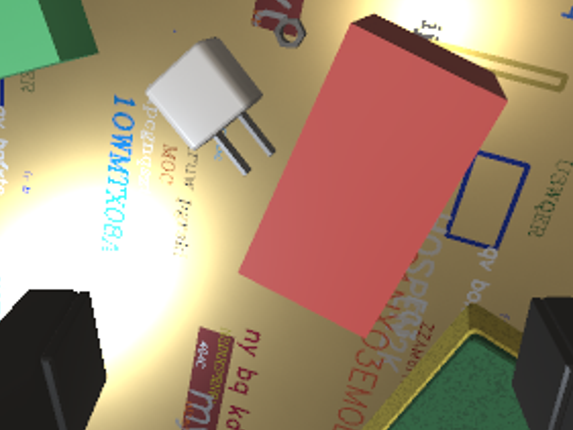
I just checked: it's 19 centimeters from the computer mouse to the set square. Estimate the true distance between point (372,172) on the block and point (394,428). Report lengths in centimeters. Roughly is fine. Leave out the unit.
11
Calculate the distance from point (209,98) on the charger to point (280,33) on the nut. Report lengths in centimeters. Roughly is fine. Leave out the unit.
3
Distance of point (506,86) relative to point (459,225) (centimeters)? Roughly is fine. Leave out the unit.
5
